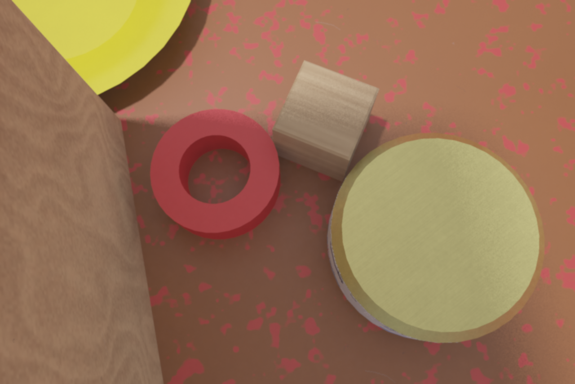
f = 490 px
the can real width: 8.4 centimeters
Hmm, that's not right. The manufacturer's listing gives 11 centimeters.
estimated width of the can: 11 centimeters
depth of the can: 25.2 centimeters
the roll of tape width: 7.5 centimeters
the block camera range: 26.9 centimeters
